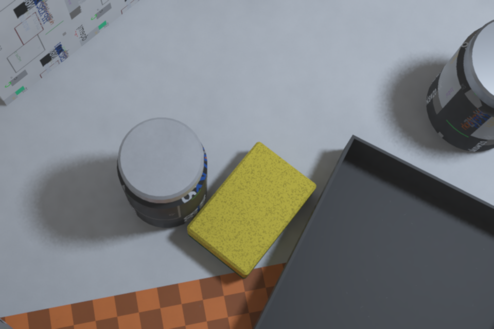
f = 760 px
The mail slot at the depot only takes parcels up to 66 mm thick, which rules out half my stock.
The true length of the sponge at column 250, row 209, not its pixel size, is 93 mm.
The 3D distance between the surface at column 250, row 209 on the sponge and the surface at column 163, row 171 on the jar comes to 97 mm.
